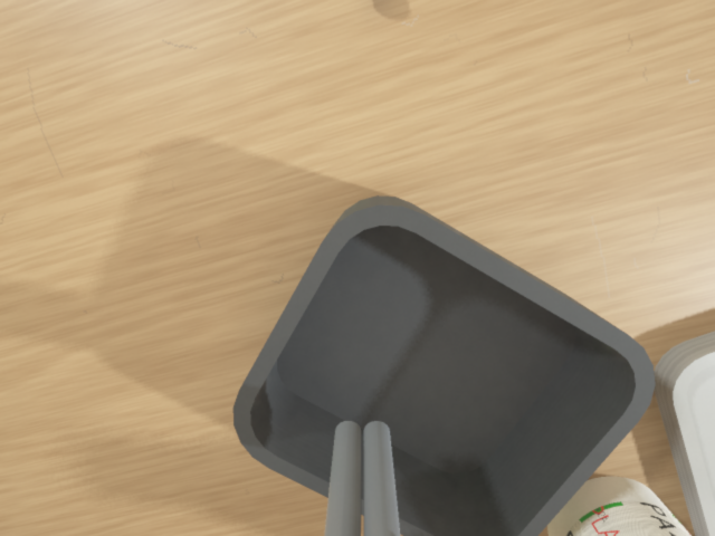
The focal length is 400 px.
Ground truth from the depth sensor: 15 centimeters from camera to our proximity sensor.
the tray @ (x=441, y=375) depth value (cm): 18.2
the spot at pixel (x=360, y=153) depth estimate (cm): 16.2
